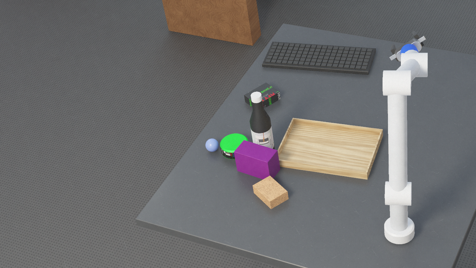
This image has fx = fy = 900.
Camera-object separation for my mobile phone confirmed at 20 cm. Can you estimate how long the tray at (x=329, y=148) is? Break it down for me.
Distance ≈ 263.9 cm
Edges: (282, 140), (376, 154)
Span in pixels = √((376 - 282)² + (154 - 140)²) = 95 px
Real span = distance × span in pixels / focal length = 263.9 × 95 / 900 = 27.9 cm
